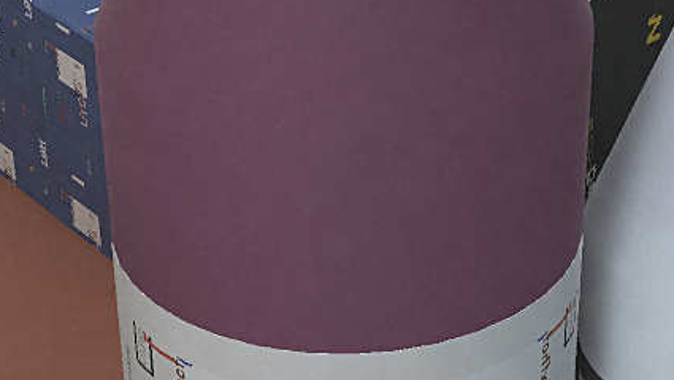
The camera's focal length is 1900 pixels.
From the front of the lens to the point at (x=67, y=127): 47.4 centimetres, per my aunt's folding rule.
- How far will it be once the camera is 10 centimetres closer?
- 37.4 centimetres
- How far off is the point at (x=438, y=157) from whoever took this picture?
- 21.9 centimetres
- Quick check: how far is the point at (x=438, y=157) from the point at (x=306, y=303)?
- 2.5 centimetres
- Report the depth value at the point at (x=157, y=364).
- 24.7 centimetres
